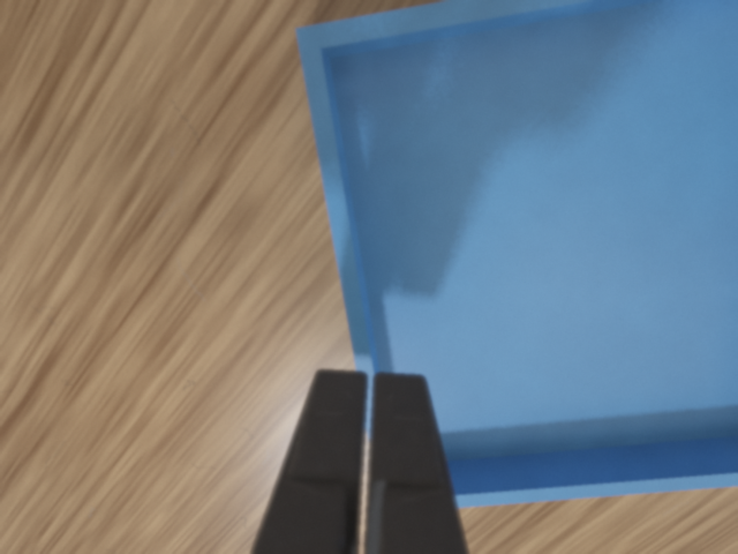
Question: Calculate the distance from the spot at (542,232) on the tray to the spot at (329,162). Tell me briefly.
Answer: That's roughly 2 inches.

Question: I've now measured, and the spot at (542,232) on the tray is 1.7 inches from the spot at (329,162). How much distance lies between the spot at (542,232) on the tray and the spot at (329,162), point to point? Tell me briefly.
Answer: It's 1.7 inches.

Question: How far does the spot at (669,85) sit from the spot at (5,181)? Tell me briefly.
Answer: Straight line: 5 inches.

